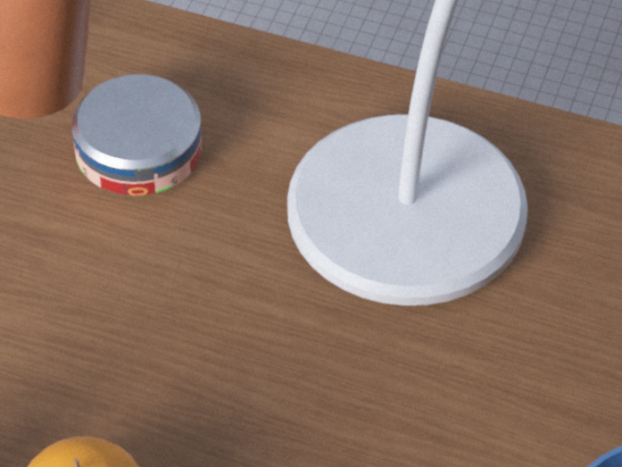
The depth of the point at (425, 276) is 46 inches.
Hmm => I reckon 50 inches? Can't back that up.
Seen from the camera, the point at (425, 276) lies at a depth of 46 inches.
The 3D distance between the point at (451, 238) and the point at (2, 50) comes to 15 inches.
